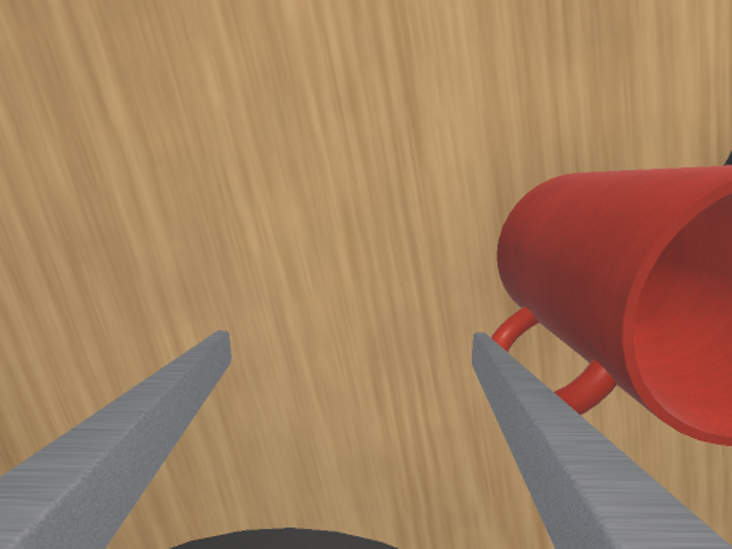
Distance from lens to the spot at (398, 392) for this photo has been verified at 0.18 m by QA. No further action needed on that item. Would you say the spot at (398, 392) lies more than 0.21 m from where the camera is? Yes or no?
no
